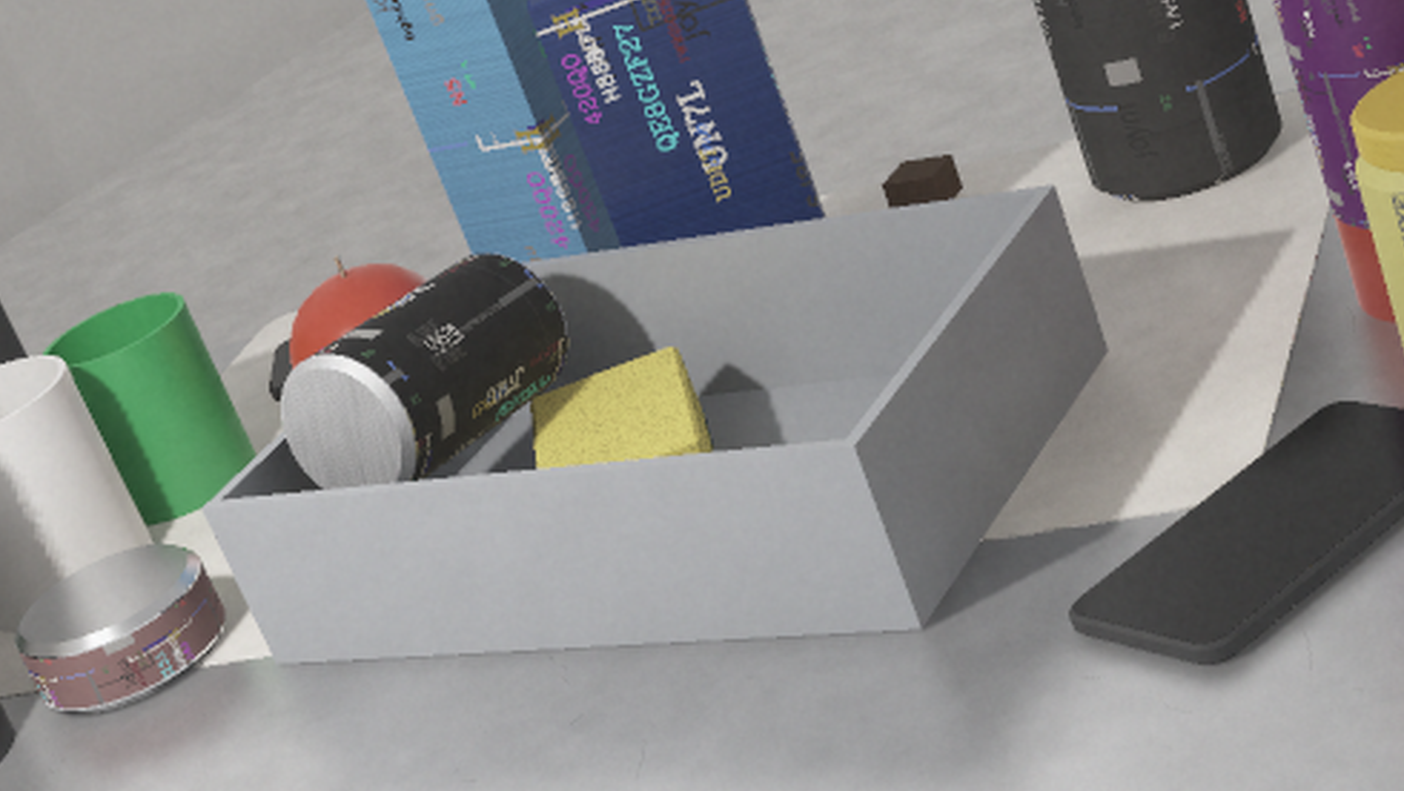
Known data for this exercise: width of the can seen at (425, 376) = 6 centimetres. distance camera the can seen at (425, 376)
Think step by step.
Physical size ~ 6.0 cm (your figure)
Opposite edges: (381, 310), (468, 445)
Size in pixels = sqrt((468 - 381)**2 + (445 - 310)**2) = 161 px
Focal length ~ 2900 px
Distance = focal length * physical size / size in pixels = 2900 * 6.0 / 161 = 108.1 cm
